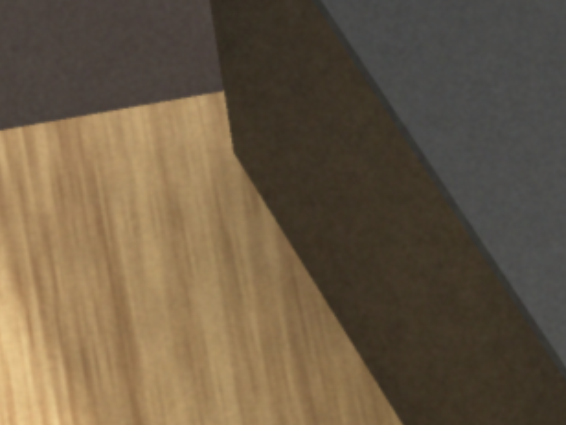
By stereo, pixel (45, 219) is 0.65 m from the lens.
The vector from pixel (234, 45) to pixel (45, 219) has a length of 0.039 m.
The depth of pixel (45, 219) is 0.65 m.
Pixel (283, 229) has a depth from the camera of 0.641 m.
